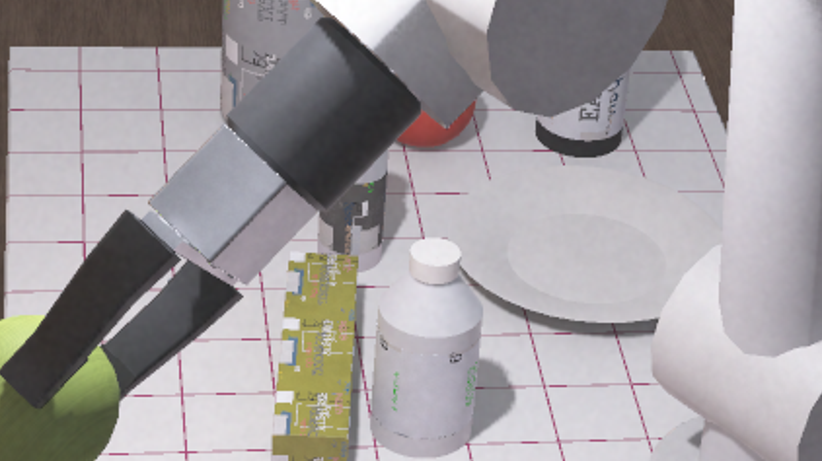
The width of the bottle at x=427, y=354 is 6 cm.
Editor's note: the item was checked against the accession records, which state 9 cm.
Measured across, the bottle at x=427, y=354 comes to 9 cm.
